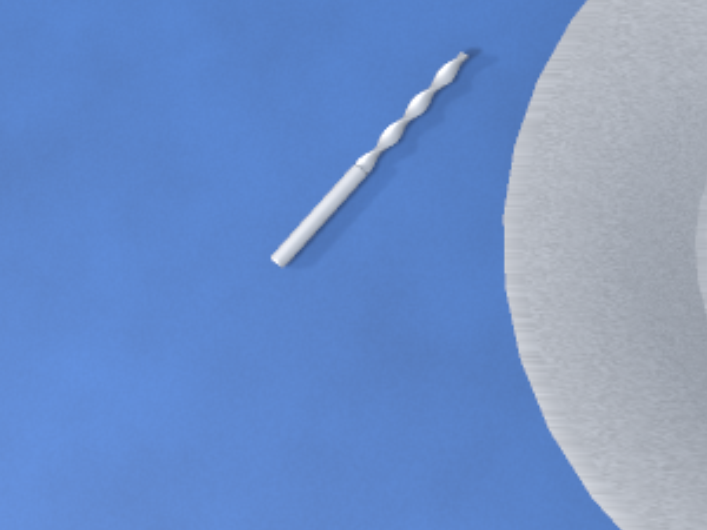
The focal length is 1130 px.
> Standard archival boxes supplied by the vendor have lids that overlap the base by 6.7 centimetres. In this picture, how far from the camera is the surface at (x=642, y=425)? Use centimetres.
18.4 centimetres.
